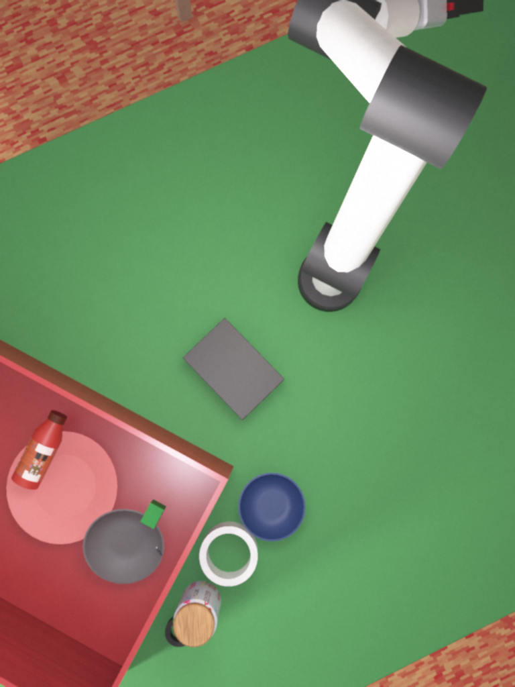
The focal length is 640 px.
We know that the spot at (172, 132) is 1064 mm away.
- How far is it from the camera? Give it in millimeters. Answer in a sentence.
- It's 1064 mm, as stated.
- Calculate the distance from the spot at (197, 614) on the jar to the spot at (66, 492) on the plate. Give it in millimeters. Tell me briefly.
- Straight line: 287 mm.
